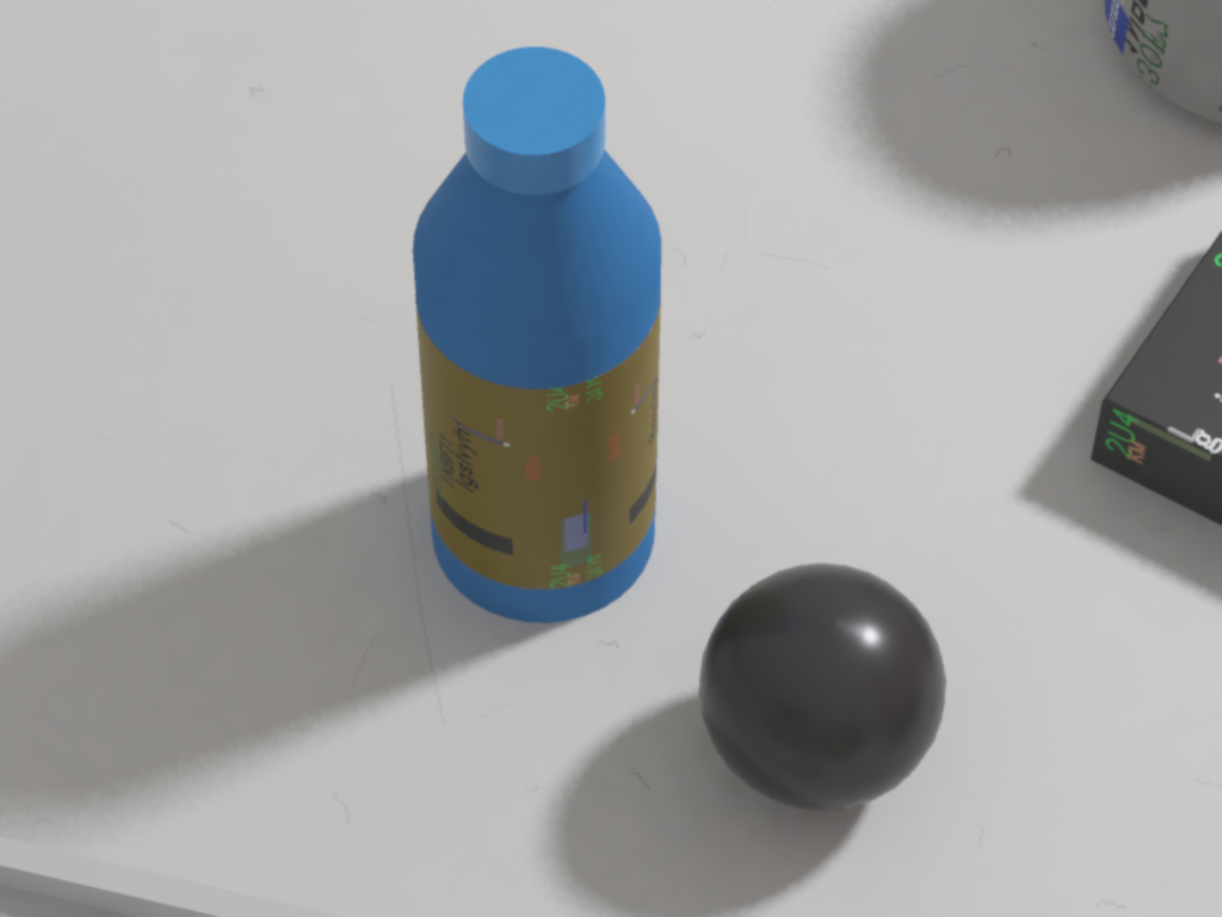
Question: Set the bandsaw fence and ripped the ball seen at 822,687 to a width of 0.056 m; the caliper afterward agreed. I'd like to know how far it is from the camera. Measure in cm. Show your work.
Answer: Actual size = 5.6 cm (from the question)
Opposite edges: (699, 686), (945, 686)
Size in the image = 945 − 699 = 246 px
Focal length ≈ 3550 px
Distance from the camera = focal length × actual size / size in the image = 3550 × 5.6 / 246 = 80.8 cm
